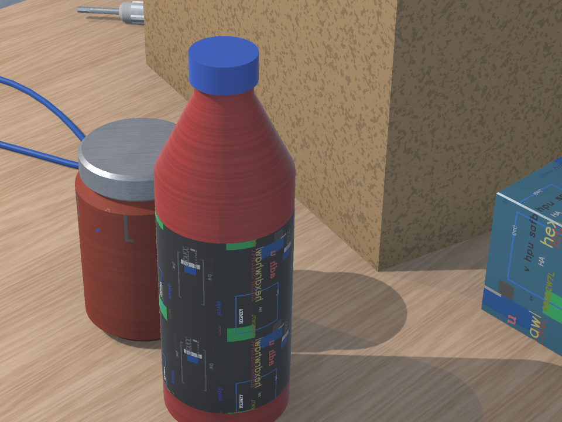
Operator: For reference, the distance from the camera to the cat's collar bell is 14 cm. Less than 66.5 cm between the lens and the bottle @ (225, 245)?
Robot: yes
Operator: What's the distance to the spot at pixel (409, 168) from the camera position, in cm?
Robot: approx. 71 cm
